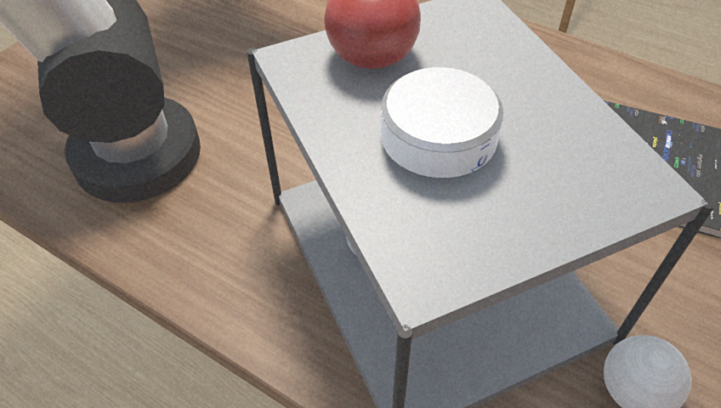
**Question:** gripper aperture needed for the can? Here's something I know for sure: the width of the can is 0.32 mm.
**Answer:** 0.32 mm can't be right. It looks like about 82 mm.

